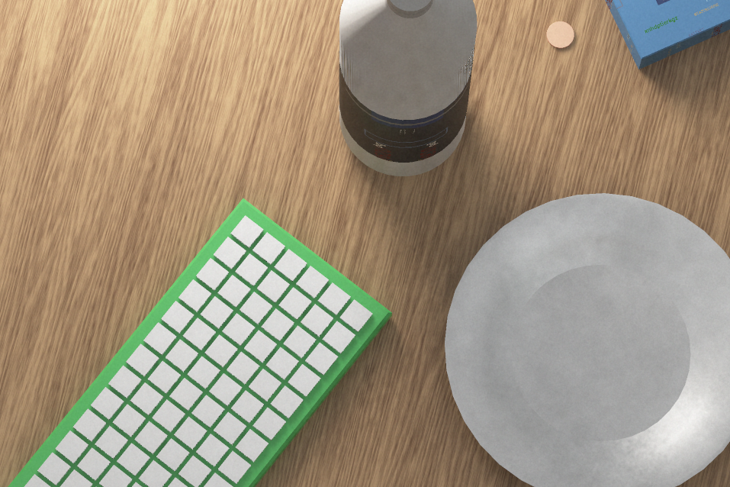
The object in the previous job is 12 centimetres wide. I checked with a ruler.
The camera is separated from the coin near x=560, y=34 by 283 centimetres.
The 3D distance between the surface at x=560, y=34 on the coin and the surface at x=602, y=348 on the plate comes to 22 centimetres.
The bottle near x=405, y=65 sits 256 centimetres from the camera.
